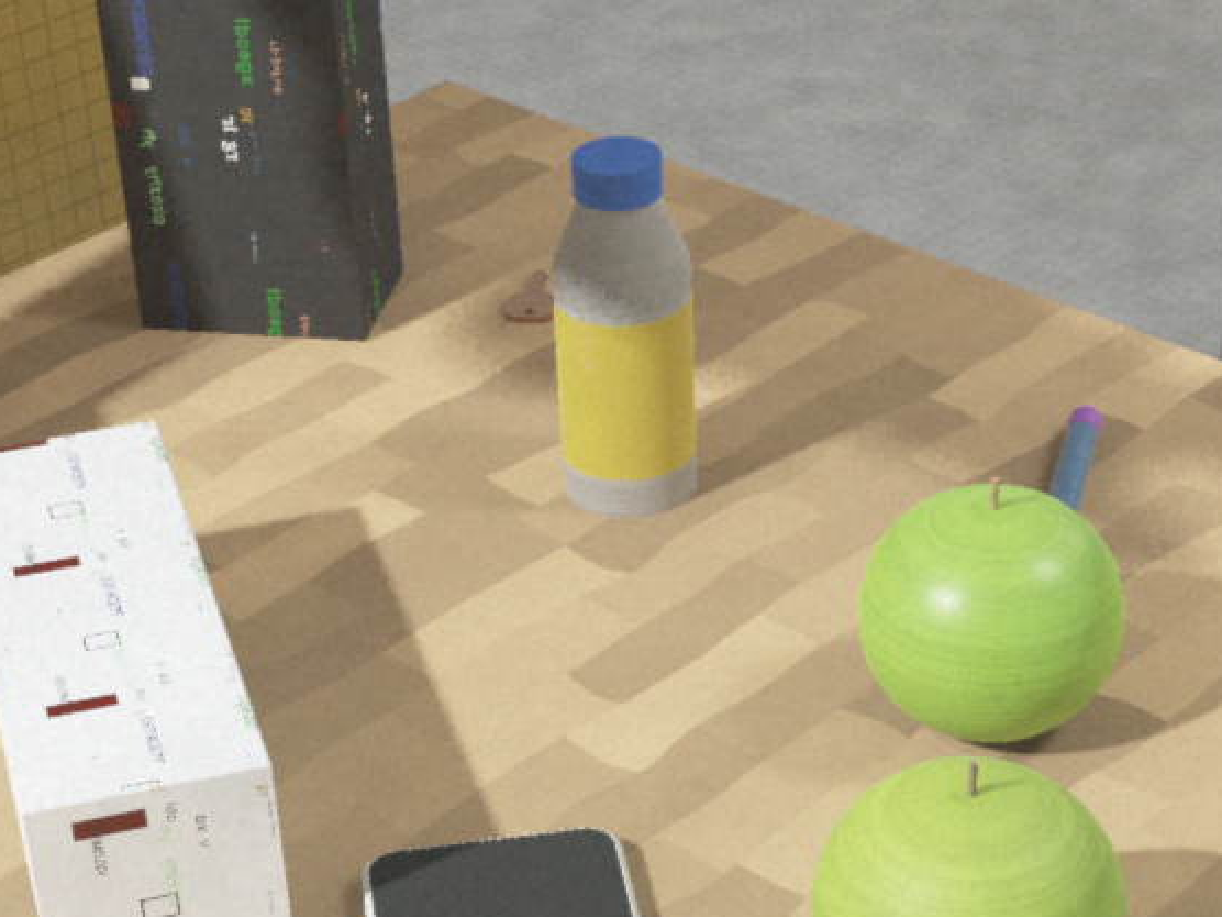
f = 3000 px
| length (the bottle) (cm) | 13 |
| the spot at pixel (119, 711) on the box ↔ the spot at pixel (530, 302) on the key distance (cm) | 38 |
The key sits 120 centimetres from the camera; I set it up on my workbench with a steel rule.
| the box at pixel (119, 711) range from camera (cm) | 86 |
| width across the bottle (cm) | 5 |
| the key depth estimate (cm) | 120 |
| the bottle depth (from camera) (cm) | 102 |
